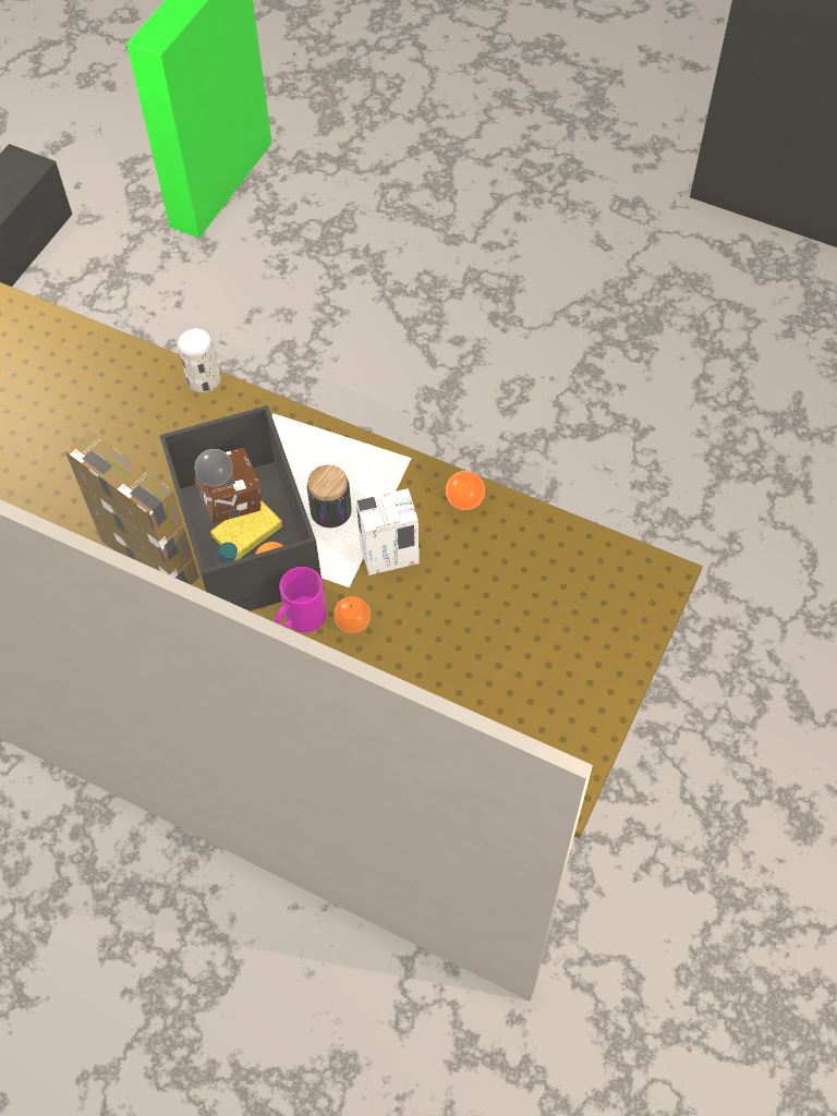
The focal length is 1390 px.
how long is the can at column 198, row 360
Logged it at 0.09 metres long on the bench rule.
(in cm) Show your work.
Actual size ≈ 9.0 cm (as stated)
No estimate is needed, so the answer is 9.0 cm.
